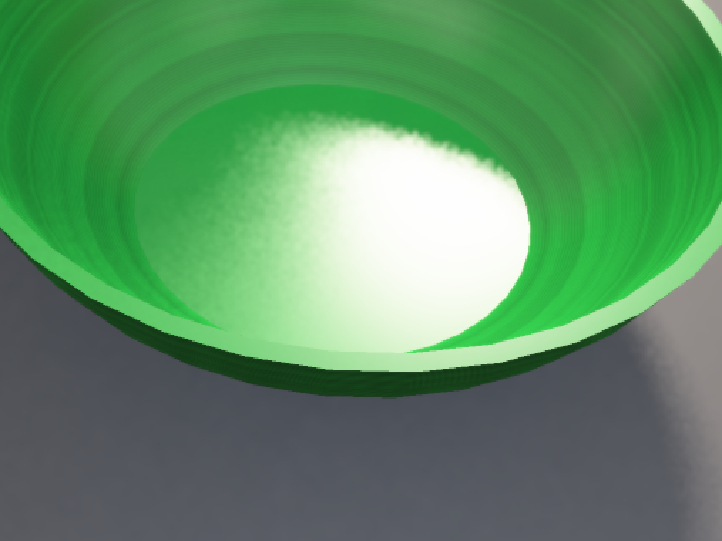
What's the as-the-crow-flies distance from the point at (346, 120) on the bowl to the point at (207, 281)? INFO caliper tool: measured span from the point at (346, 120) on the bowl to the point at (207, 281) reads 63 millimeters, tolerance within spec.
63 millimeters.
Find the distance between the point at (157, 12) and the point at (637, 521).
161 millimeters.
